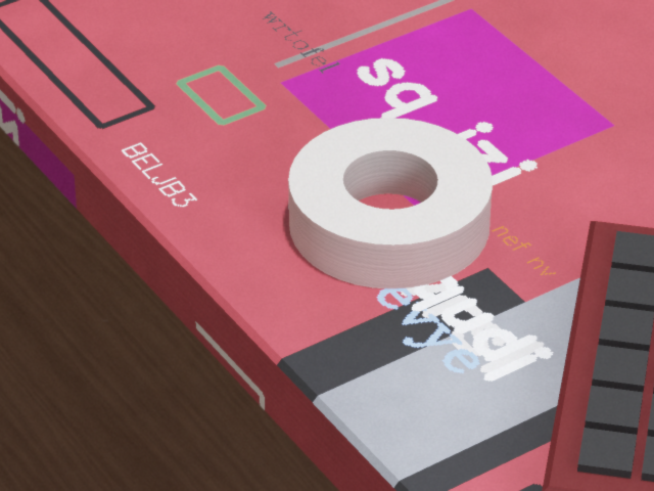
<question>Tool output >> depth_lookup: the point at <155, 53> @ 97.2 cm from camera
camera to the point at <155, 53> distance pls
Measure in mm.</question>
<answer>972</answer>
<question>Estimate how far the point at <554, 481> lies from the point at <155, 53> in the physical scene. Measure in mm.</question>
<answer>270</answer>
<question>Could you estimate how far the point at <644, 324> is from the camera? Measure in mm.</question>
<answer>832</answer>
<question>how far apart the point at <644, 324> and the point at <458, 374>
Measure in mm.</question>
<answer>61</answer>
